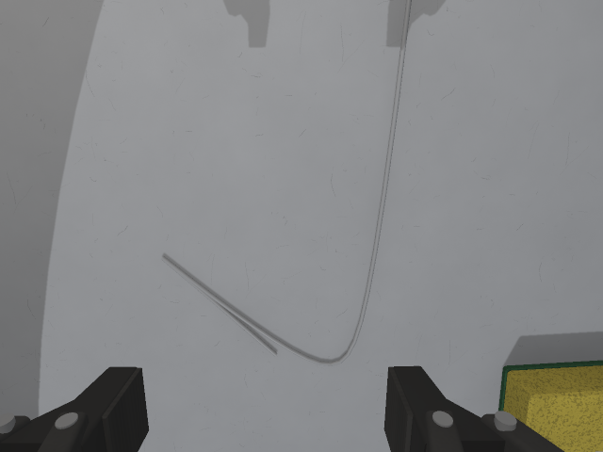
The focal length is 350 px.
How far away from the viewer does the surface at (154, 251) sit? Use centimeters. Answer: 27.3 cm
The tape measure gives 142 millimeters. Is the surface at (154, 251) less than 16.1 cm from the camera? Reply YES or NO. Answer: YES
